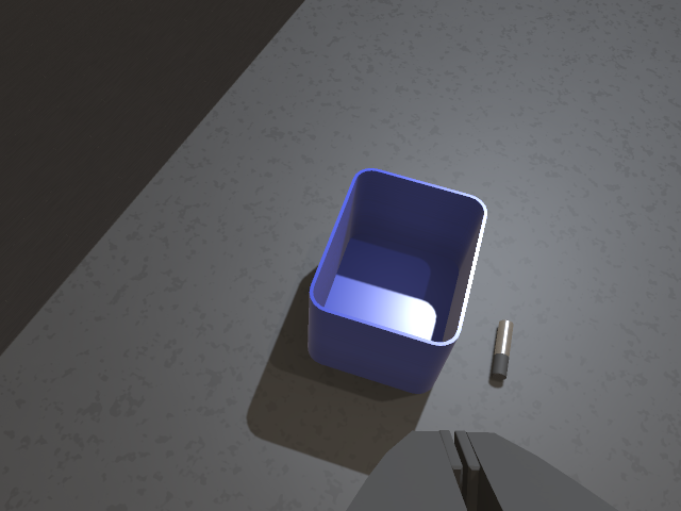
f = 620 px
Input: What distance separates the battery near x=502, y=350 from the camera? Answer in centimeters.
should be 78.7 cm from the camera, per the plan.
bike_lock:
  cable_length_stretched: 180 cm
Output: 44 cm
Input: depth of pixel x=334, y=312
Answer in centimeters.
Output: 36.9 cm
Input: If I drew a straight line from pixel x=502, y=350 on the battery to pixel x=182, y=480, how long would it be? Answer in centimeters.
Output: 23.4 cm
